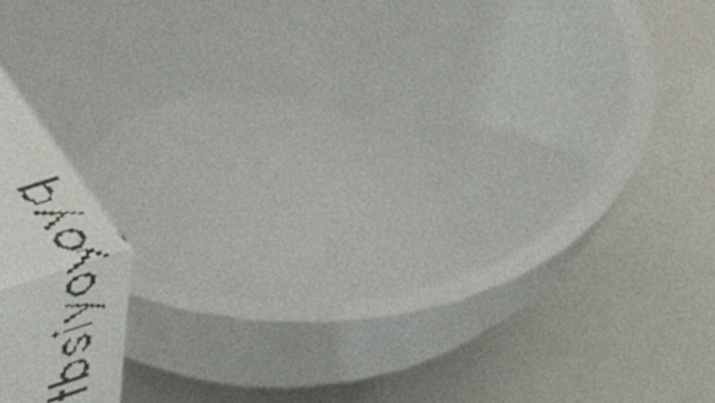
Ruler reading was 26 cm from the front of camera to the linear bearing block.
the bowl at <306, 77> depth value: 55.3 cm
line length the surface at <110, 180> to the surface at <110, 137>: 0.8 cm
